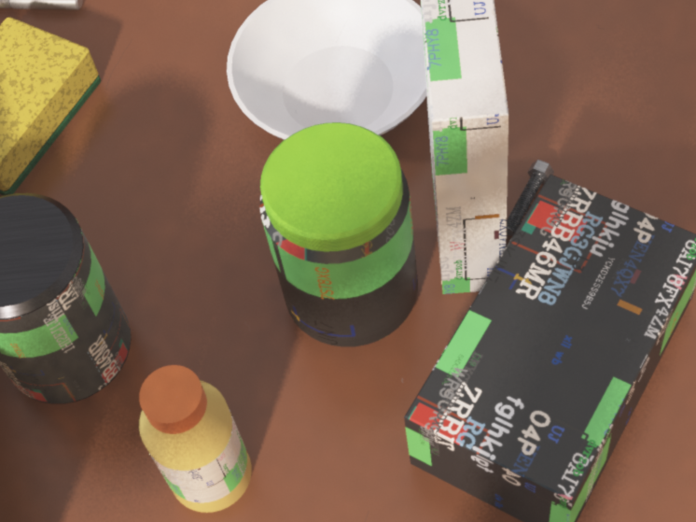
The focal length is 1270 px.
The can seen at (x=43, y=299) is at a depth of 62.6 centimetres.
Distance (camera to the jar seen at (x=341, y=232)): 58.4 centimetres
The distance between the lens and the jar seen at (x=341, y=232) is 58.4 centimetres.
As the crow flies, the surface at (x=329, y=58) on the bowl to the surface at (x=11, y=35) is 19.4 centimetres.
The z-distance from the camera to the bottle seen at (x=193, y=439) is 57.6 centimetres.
